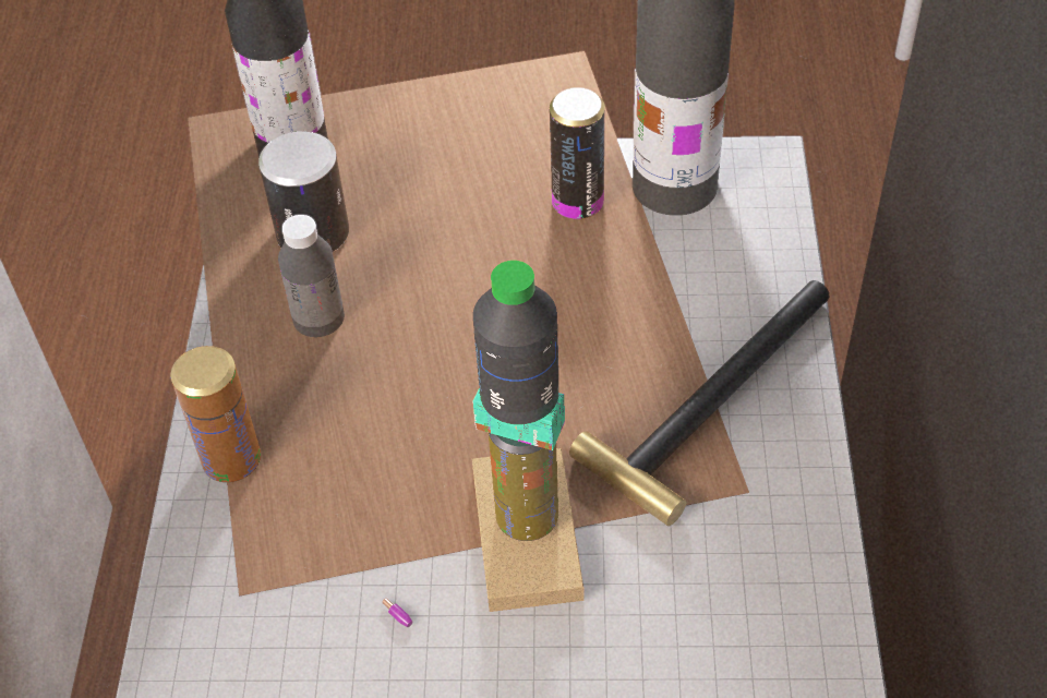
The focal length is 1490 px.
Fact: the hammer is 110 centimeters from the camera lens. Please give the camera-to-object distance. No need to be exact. 110 centimeters
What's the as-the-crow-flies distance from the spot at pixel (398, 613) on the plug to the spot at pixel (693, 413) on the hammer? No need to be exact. around 26 centimeters
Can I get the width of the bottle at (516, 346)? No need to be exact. around 5 centimeters
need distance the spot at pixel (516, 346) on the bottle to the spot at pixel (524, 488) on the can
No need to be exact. around 15 centimeters
